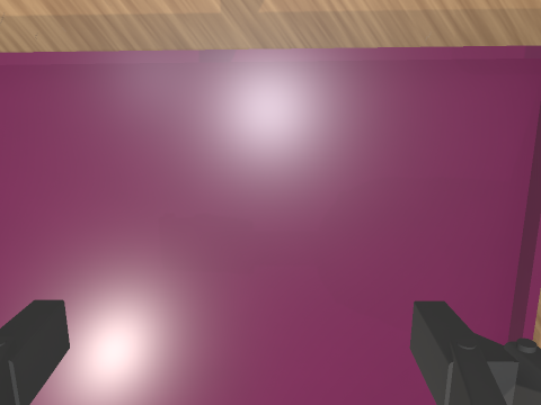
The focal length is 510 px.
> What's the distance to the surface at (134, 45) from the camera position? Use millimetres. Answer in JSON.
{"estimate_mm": 236}
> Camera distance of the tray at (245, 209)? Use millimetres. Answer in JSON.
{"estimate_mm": 254}
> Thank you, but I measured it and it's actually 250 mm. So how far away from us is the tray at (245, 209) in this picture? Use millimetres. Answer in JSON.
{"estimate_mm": 250}
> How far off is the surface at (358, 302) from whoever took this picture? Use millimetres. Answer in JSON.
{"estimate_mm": 264}
